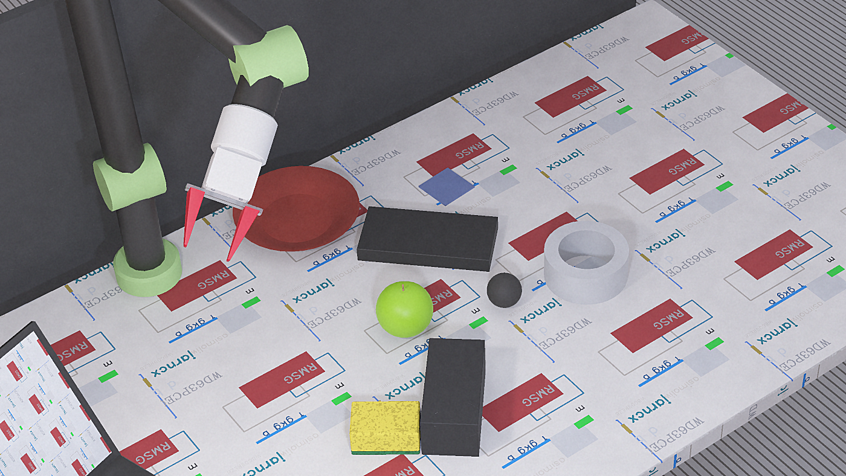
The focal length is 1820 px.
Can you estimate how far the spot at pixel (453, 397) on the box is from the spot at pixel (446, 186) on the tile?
0.46 m.

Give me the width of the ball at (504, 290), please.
0.05 m.

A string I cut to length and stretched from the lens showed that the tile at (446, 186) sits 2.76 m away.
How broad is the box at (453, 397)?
0.08 m.

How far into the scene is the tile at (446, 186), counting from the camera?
2.76 m.

